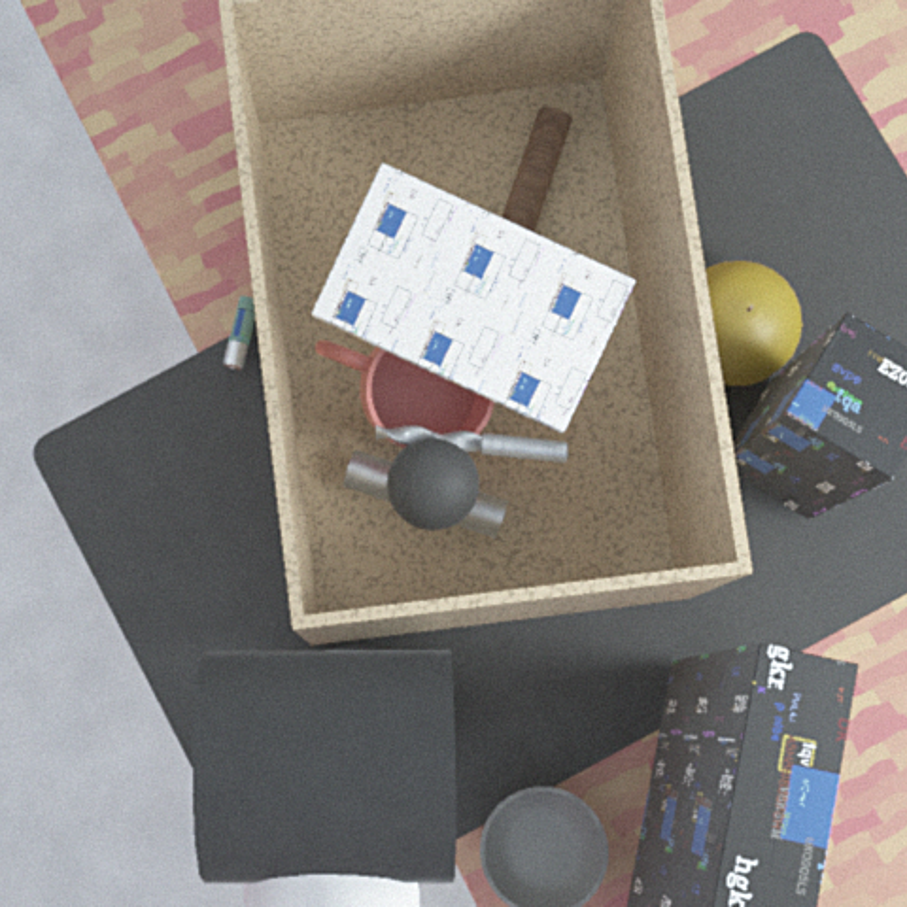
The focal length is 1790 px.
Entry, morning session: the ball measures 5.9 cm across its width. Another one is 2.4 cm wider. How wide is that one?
That comes to 8.3 cm.

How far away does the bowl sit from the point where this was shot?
129.2 cm from the camera.

